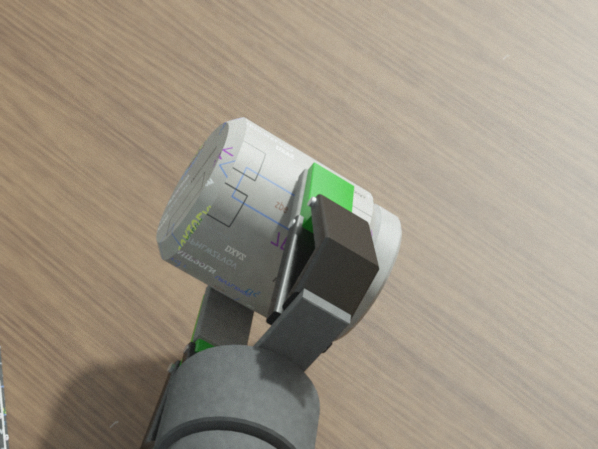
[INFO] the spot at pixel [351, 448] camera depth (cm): 73
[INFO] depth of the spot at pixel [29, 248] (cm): 79
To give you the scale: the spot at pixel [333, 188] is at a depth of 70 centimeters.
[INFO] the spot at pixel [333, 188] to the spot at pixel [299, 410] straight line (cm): 13
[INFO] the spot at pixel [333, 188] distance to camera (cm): 70
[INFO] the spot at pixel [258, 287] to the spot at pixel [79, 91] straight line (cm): 24
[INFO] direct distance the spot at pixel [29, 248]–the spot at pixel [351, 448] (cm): 22
